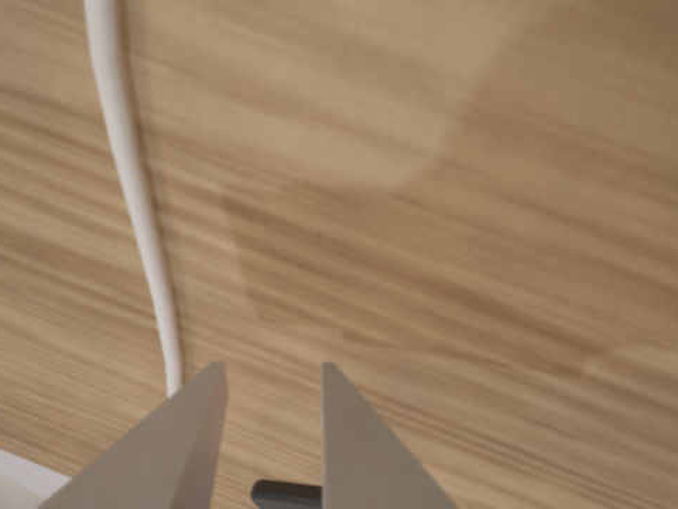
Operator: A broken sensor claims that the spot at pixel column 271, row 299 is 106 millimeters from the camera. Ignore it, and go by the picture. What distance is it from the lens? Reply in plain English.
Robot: Around 120 millimeters.
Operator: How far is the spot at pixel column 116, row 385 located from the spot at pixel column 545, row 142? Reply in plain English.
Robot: It comes to 180 millimeters.
